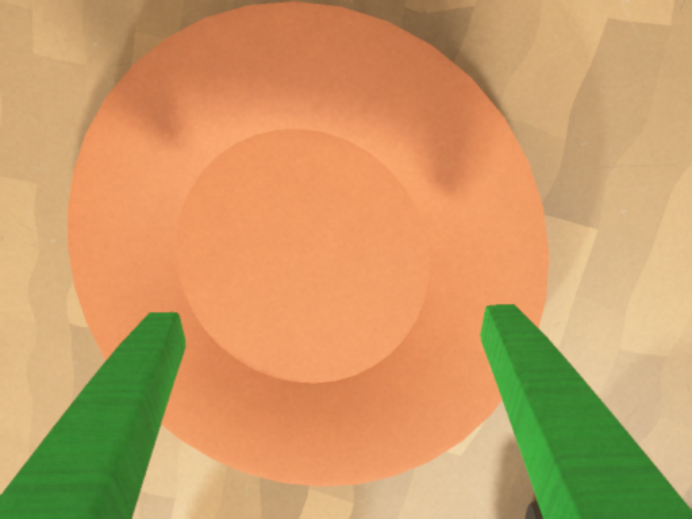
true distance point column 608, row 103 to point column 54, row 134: 19 cm.
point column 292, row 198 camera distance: 17 cm.
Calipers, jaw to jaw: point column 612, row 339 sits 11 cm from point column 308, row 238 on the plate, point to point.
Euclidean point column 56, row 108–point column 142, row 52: 4 cm.
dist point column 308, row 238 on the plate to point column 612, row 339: 11 cm.
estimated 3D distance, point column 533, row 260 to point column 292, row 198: 8 cm.
